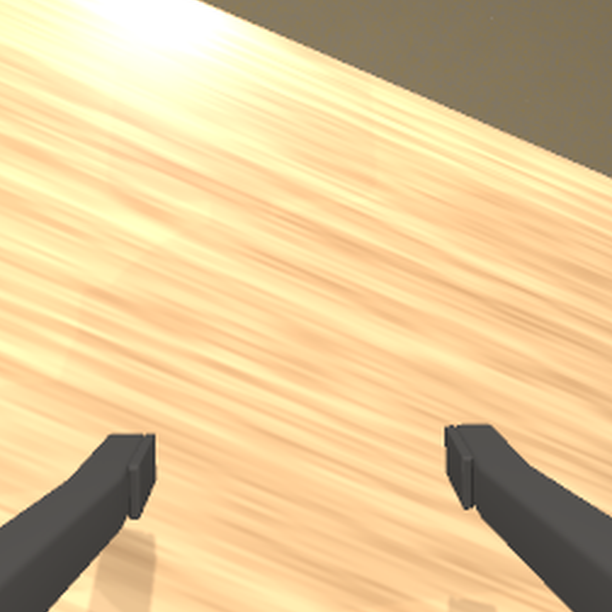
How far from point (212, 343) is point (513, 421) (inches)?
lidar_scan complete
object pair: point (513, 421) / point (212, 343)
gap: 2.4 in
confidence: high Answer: I get 2.4 in.
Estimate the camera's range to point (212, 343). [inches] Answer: The camera is 5.2 in from point (212, 343).
